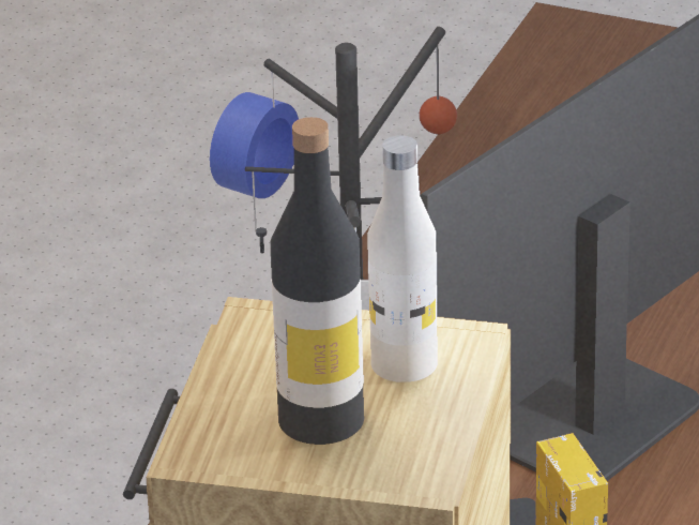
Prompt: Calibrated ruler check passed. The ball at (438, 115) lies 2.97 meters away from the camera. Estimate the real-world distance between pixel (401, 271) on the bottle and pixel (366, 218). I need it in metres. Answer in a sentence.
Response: The segment joining pixel (401, 271) on the bottle and pixel (366, 218) has a length of 2.09 meters.

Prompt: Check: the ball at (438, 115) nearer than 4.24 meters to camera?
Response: Yes.

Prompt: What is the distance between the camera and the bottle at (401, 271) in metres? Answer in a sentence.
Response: Seen from the camera, the bottle at (401, 271) lies at a depth of 2.33 meters.

